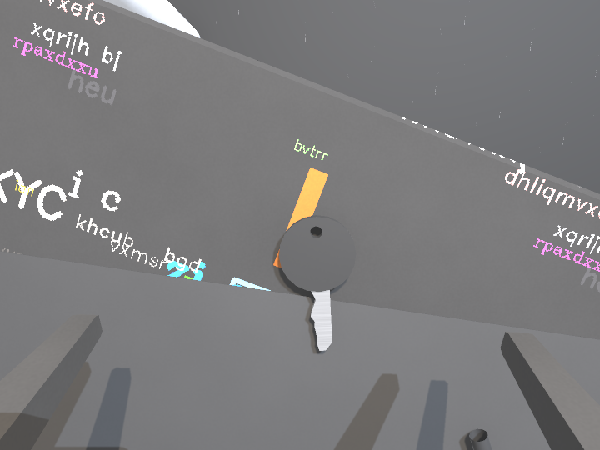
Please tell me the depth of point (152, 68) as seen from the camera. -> ~14 cm
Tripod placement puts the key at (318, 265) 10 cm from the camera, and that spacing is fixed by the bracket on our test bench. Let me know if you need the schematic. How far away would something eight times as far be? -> 80 cm
